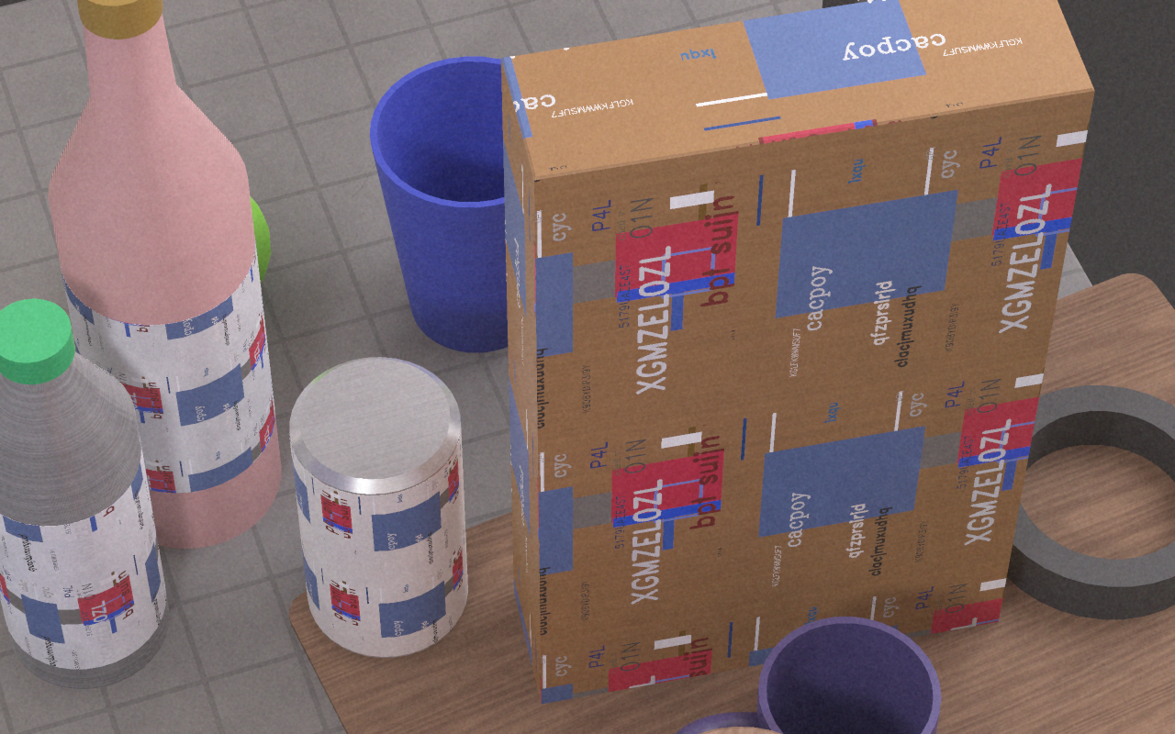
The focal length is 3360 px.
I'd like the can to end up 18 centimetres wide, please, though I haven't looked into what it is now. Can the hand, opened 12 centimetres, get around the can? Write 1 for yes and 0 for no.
1
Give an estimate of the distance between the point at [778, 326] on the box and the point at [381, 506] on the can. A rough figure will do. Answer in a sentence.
Taking depth into account, the point at [778, 326] on the box and the point at [381, 506] on the can are 18 centimetres apart.
